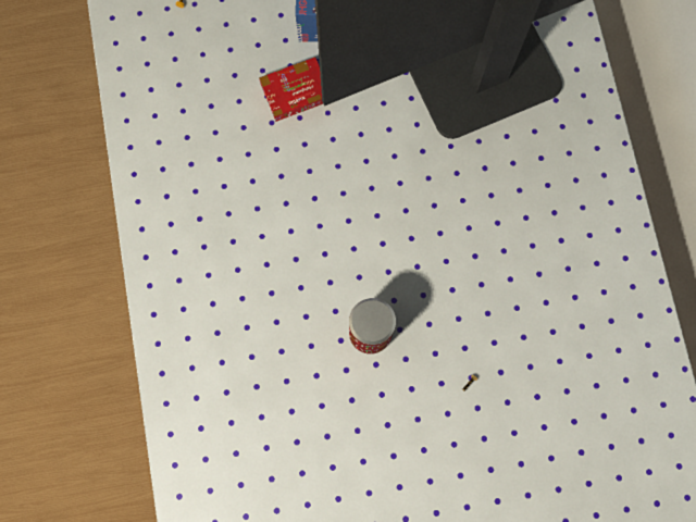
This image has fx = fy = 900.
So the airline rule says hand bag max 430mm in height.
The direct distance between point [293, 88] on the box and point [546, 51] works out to 418mm.
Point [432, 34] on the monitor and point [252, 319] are 501mm apart.
